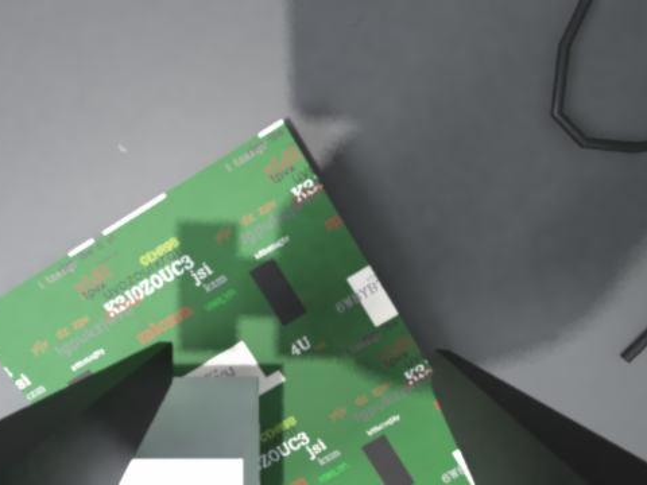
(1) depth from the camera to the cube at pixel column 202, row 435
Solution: 11.4cm
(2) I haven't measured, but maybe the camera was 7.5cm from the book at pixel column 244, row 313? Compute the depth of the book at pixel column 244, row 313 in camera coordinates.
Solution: 14.7cm
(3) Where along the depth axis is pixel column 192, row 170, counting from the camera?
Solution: 15.1cm
